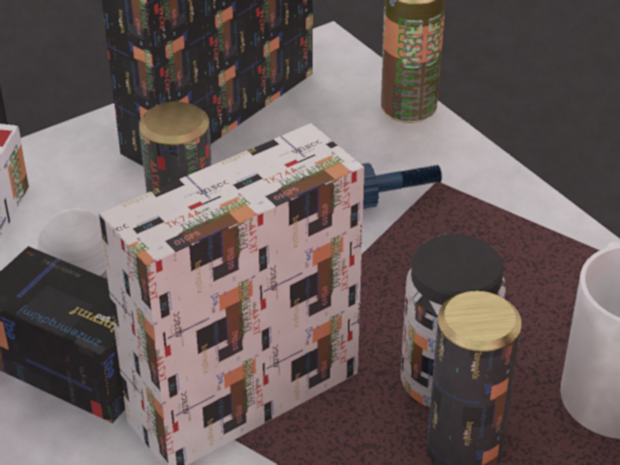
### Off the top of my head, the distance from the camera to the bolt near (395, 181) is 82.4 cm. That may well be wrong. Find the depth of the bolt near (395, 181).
112.2 cm.

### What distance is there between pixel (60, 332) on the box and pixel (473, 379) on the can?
My estimate is 28.9 cm.

